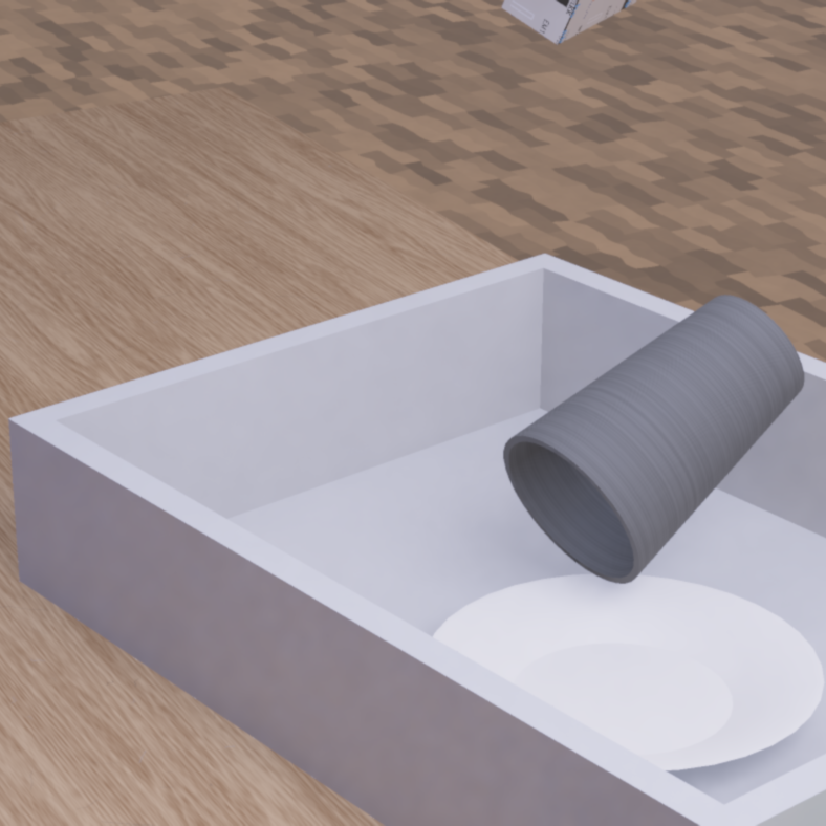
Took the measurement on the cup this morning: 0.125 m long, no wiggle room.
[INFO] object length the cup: 0.125 m.
